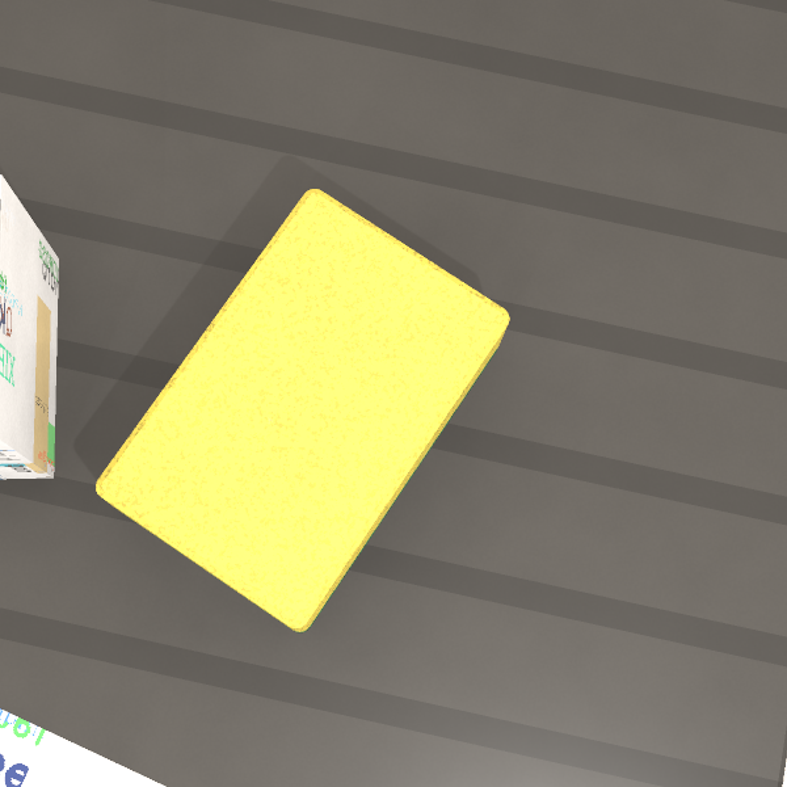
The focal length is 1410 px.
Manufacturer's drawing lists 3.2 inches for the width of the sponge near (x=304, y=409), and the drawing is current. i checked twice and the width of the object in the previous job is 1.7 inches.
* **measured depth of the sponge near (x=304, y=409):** 17.7 inches.
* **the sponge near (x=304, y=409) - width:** 3.2 inches.
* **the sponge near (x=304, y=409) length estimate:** 4.8 inches.
